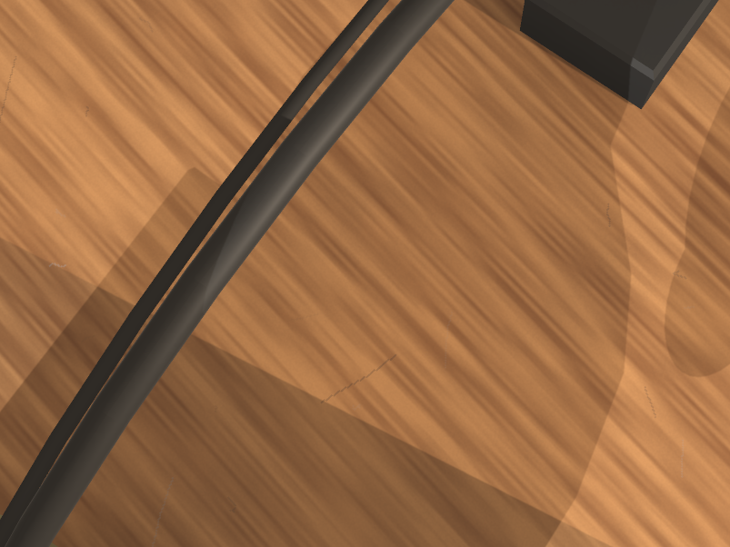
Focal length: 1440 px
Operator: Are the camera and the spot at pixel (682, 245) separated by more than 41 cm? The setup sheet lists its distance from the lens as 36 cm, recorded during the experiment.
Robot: No.
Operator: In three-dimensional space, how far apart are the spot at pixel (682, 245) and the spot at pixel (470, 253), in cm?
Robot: 5
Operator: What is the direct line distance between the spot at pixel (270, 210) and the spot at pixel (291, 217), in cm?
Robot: 23
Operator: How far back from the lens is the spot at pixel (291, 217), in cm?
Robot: 37
